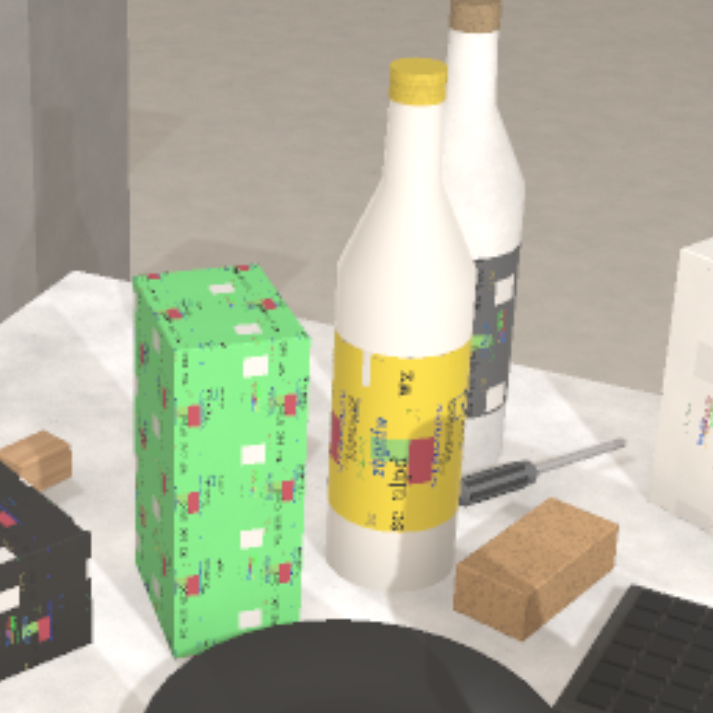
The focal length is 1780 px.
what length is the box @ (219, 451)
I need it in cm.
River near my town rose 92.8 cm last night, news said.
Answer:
Roughly 19.9 centimeters
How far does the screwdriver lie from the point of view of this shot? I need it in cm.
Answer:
Roughly 111.3 centimeters
